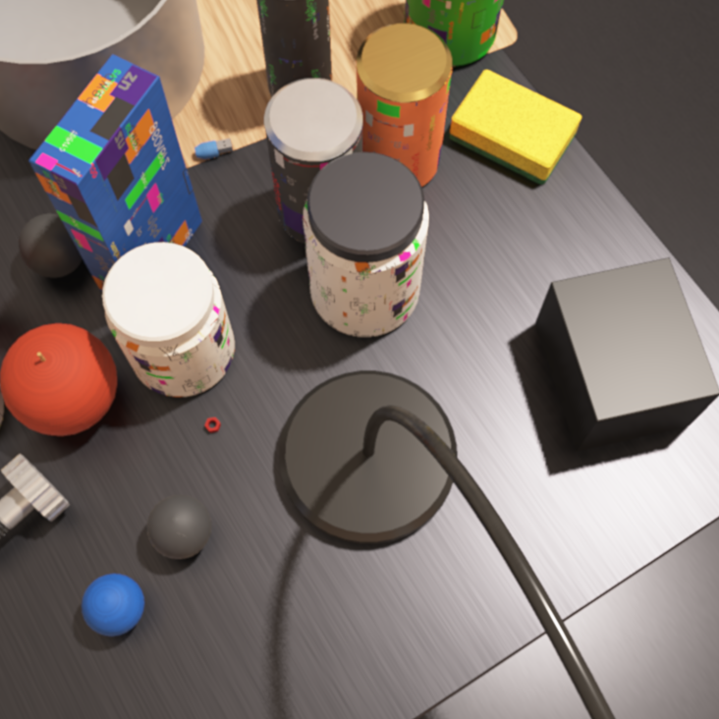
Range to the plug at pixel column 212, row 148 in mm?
about 784 mm
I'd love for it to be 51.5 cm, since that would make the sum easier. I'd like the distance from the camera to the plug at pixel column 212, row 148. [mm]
about 784 mm
